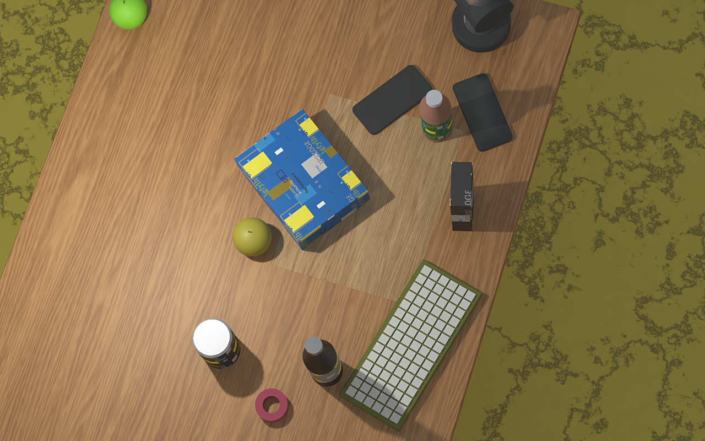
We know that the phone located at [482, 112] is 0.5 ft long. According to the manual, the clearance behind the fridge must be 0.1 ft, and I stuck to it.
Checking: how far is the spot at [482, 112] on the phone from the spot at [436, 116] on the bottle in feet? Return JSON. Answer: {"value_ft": 0.5}
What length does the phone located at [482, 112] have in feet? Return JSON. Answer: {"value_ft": 0.5}
